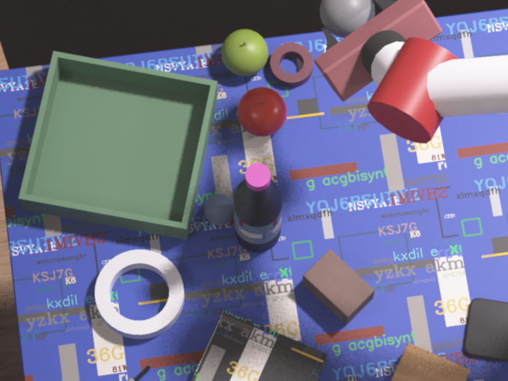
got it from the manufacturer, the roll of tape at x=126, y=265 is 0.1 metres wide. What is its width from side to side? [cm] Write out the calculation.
Actual size ≈ 10.0 cm (your figure)
There's nothing to calculate: the width is 10.0 cm.
